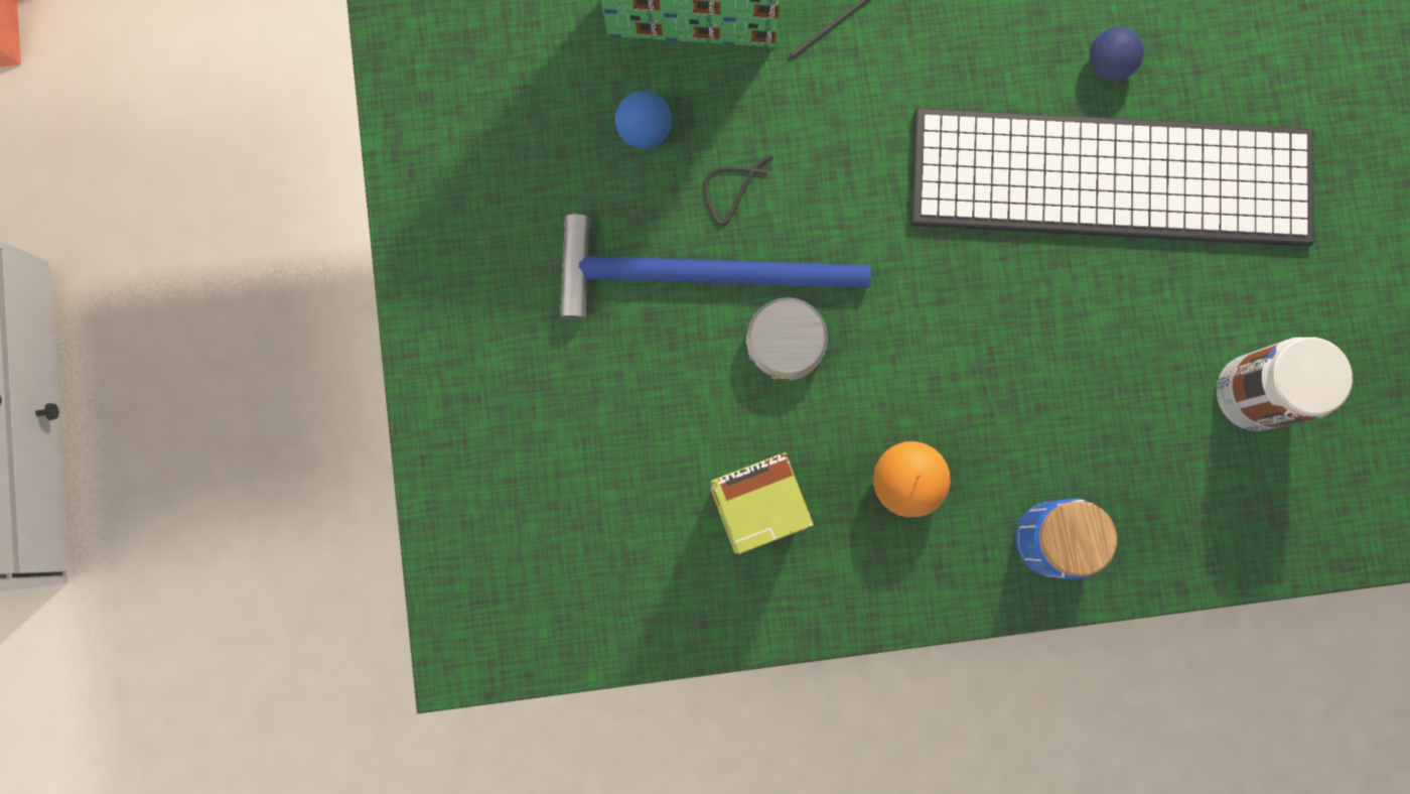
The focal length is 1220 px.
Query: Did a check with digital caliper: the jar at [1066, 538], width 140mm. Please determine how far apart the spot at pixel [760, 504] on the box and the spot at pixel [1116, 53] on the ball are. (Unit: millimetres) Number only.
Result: 879
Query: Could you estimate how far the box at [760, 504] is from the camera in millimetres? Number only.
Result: 1505
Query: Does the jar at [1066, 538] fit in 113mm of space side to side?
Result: No.
